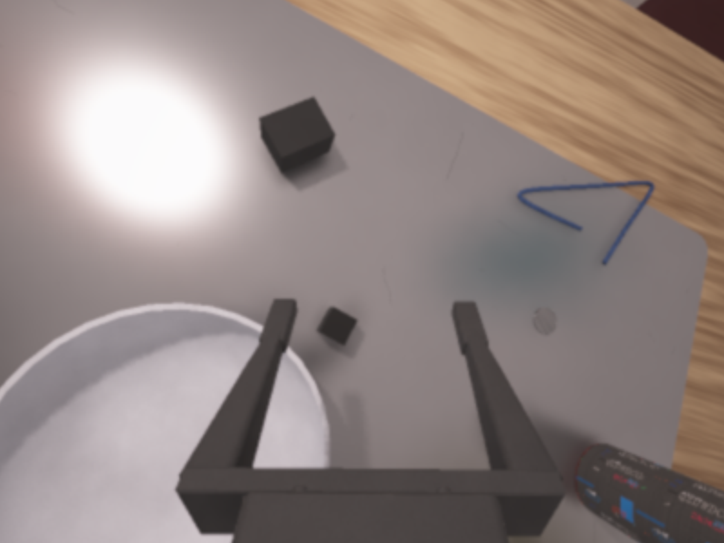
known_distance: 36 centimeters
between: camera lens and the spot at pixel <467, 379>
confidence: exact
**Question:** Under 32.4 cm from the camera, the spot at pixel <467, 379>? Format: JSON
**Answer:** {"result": false}

